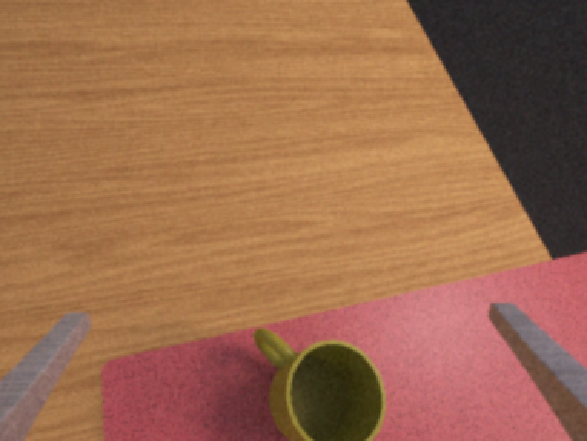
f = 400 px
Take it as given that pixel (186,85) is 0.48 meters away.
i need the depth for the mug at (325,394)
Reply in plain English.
Seen from the camera, the mug at (325,394) lies at a depth of 0.359 meters.

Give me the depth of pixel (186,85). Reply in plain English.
Measured from the camera, pixel (186,85) is 0.48 meters away.

